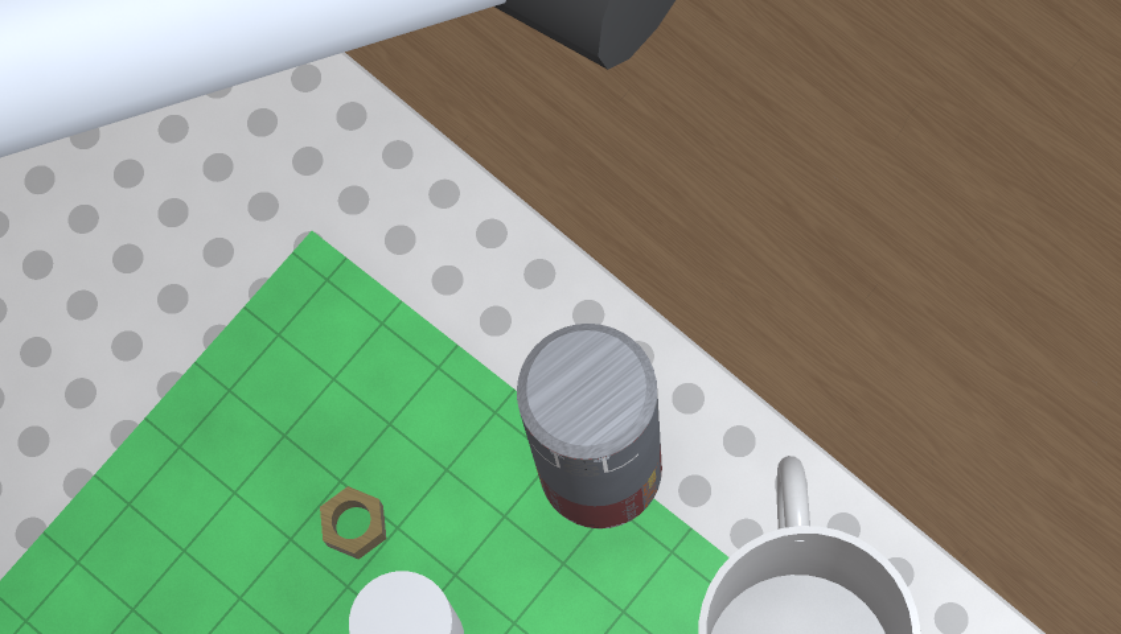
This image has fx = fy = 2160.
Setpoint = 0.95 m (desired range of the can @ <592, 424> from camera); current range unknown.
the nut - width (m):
0.029
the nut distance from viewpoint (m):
0.928
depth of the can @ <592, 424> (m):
0.804
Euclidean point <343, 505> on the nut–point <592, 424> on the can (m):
0.168
